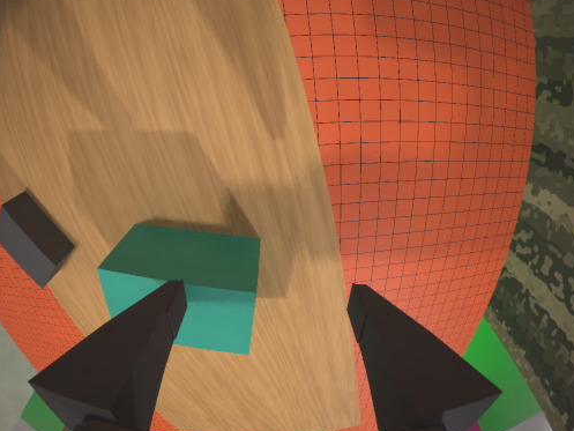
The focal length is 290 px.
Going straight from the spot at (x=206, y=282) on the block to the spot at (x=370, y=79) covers 13.7 centimeters.
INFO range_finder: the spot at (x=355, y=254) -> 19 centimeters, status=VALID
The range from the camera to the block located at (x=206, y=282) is 13.3 centimeters.
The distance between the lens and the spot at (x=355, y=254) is 19 centimeters.
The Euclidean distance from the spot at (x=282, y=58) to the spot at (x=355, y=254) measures 13.2 centimeters.
